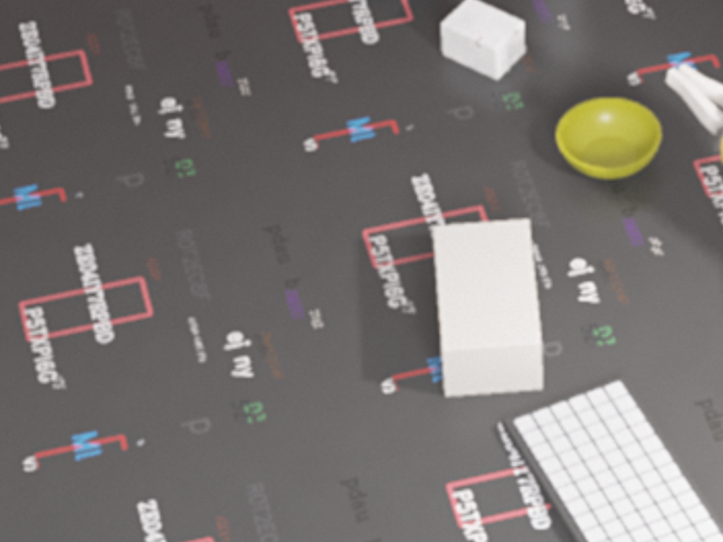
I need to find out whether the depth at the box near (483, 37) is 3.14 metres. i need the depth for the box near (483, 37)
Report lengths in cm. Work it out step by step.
Physical span ≈ 8.4 cm
Edges: (446, 20), (518, 54)
Span in pixels = √((518 − 446)² + (54 − 20)²) = 80 px
Focal length ≈ 3280 px
Depth = focal length × physical span / span in pixels = 3280 × 8.4 / 80 = 344.4 cm
